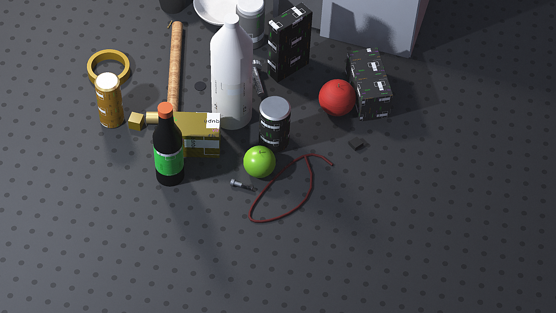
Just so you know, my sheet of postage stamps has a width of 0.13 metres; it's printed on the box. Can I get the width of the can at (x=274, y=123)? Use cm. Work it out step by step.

Distance ≈ 255.2 cm
Edge pixels: (259, 123), (289, 124)
Apparent size = √((289 - 259)² + (124 - 123)²) = 30 px
Focal length ≈ 1210 px
Real size = distance × apparent size / focal length = 255.2 × 30 / 1210 = 6.3 cm
